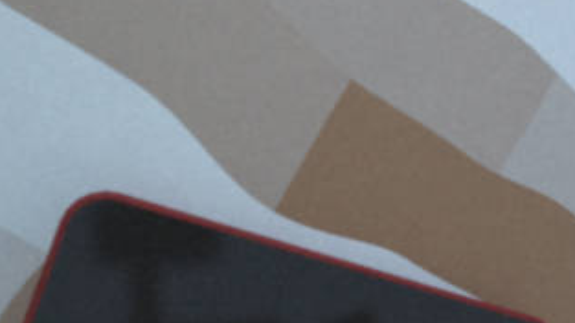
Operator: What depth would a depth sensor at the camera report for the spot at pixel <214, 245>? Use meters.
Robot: approx. 0.126 meters
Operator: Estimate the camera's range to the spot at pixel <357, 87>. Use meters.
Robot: approx. 0.149 meters
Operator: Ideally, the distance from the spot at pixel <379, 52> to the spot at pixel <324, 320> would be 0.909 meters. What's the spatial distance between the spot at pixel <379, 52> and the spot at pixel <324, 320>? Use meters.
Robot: approx. 0.08 meters
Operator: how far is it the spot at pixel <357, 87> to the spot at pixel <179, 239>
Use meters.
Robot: approx. 0.066 meters
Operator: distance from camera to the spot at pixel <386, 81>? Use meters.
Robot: approx. 0.151 meters
